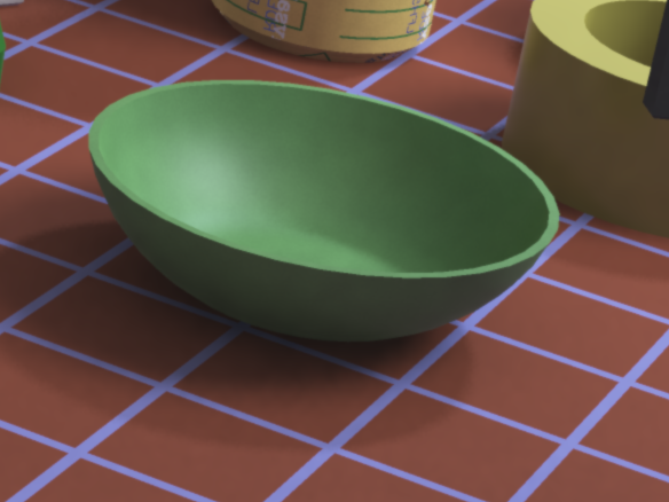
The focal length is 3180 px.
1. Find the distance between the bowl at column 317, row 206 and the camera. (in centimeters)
97.1cm.
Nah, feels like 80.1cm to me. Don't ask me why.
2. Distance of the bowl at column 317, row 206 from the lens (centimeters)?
97.1cm.
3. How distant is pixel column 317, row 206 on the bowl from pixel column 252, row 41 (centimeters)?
16.4cm.
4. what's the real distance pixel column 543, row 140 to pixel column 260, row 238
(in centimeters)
12.8cm.
